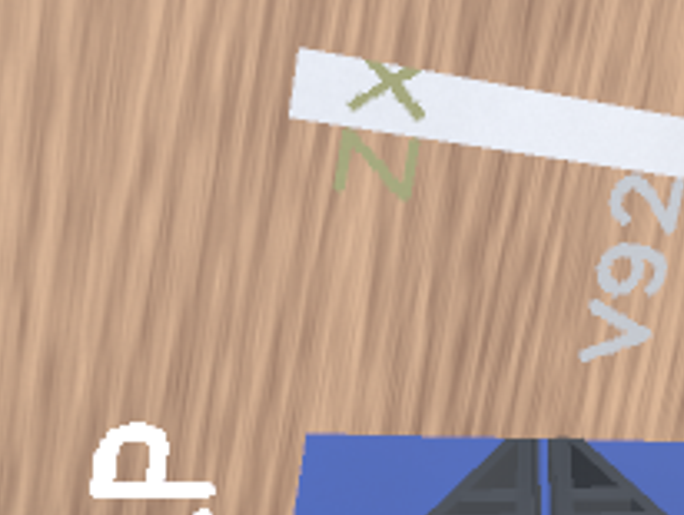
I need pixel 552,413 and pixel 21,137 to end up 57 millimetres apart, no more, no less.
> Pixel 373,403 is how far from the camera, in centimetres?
17.6 cm
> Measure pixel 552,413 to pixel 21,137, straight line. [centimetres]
8.7 cm
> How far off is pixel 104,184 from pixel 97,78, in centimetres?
1.3 cm
